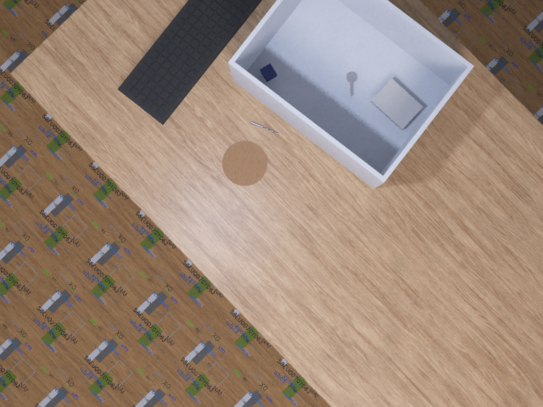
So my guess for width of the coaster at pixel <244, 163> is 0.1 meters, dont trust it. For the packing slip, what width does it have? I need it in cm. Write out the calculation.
Depth: about 214.2 cm
Endpoints: (228, 147), (260, 178)
Apparent size = sqrt((260 - 228)^2 + (178 - 147)^2) = 45 px
Focal length: about 950 px
True size = depth * apparent size / focal length = 214.2 * 45 / 950 = 10.1 cm
